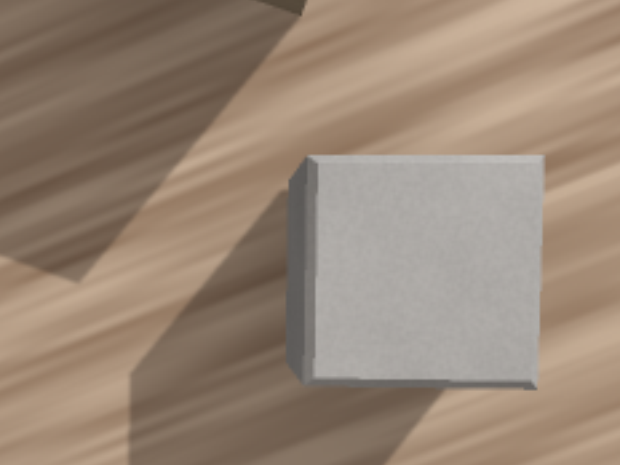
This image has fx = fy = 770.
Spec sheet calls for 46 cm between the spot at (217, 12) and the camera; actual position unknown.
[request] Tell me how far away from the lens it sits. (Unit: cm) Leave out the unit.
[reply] 13.3
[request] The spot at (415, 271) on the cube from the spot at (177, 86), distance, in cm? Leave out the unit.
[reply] 5.5
